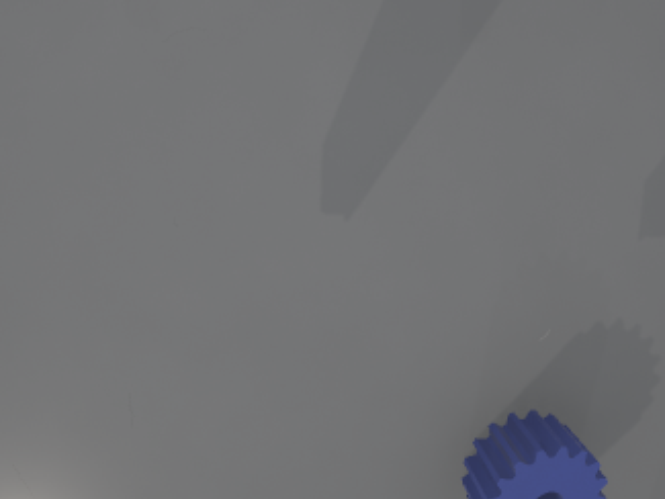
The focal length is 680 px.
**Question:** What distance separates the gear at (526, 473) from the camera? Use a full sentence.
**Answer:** The camera depth at the gear at (526, 473) is 6.4 inches.

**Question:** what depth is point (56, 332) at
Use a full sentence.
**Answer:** Measured from the camera, point (56, 332) is 6.6 inches away.

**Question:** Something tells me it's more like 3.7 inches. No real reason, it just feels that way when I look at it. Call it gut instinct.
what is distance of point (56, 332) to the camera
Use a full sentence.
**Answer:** The camera depth at point (56, 332) is 6.6 inches.

